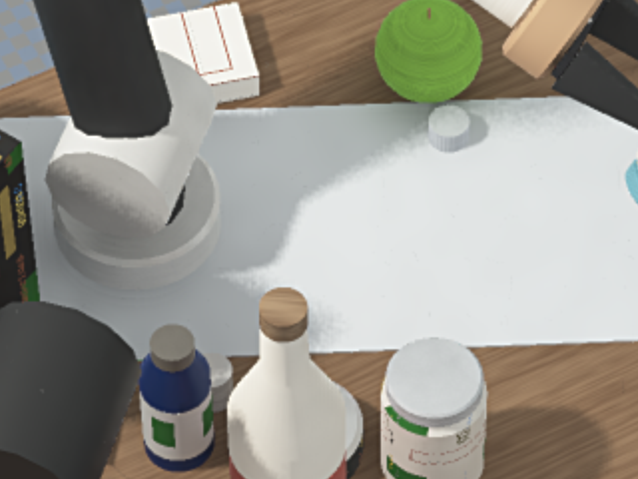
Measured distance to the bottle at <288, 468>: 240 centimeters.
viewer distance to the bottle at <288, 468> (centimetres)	240
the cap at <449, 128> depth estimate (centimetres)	277
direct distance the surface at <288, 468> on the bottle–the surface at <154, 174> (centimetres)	29
